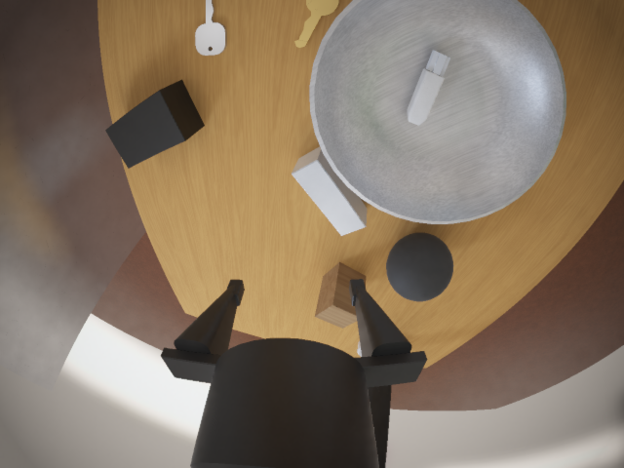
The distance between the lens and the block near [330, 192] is 8.2 in.
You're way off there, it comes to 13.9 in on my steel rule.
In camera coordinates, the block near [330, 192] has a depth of 13.9 in.
